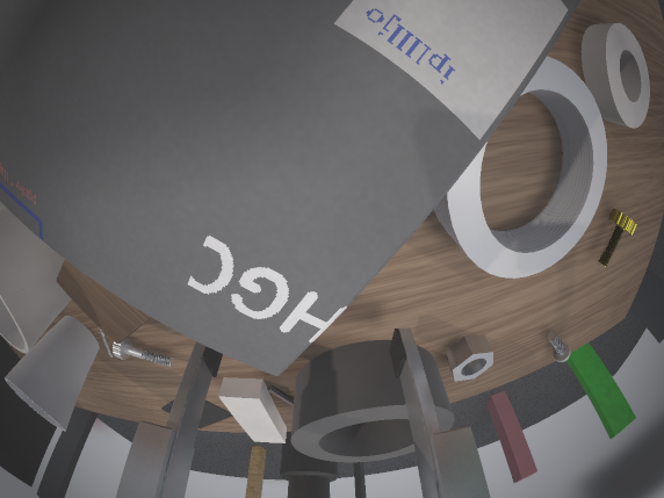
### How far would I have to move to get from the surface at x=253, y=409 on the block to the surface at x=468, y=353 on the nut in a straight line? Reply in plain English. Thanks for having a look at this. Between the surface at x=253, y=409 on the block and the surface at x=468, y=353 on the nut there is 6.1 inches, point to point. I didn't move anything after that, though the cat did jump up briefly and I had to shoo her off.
A string stretched from the surface at x=253, y=409 on the block to the surface at x=468, y=353 on the nut would measure 6.1 inches.

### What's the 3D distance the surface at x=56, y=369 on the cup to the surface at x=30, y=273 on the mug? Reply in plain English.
Going straight from the surface at x=56, y=369 on the cup to the surface at x=30, y=273 on the mug covers 4.4 inches.

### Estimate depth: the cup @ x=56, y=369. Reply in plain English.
The distance between the lens and the cup @ x=56, y=369 is 4.2 inches.

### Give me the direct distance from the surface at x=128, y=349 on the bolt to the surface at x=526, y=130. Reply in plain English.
The distance from the surface at x=128, y=349 on the bolt to the surface at x=526, y=130 is 10.9 inches.

